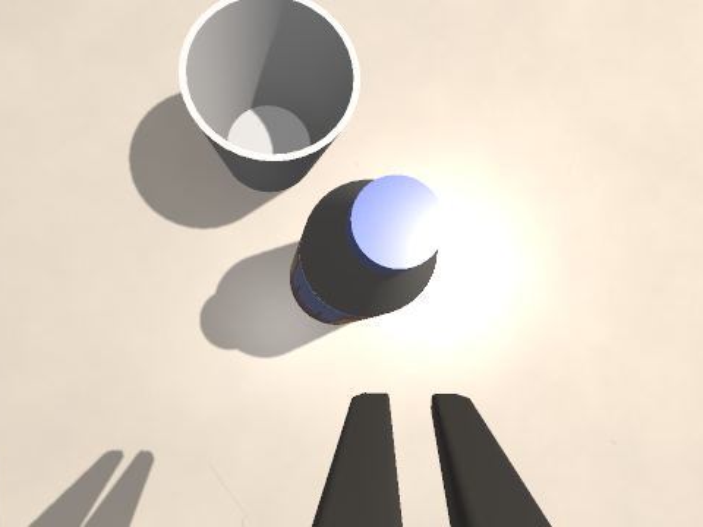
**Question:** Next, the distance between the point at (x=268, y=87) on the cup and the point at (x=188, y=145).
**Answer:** 2.3 inches

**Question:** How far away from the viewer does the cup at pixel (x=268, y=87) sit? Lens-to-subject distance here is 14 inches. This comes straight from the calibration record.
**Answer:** 14 inches

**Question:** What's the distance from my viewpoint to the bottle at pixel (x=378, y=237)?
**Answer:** 7.9 inches

